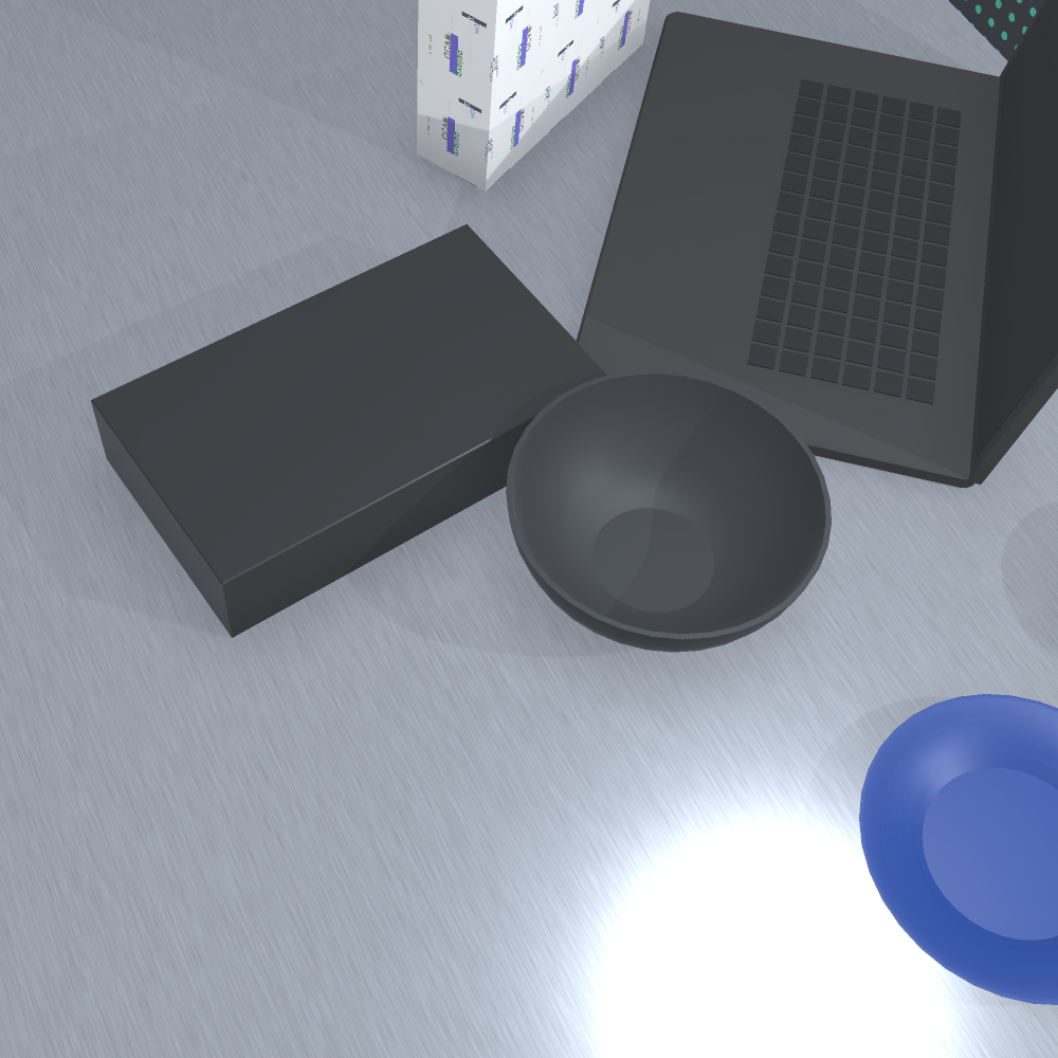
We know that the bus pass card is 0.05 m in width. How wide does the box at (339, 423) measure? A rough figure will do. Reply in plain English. About 0.15 m across.
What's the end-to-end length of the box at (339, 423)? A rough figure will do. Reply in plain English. It measures roughly 0.25 m.
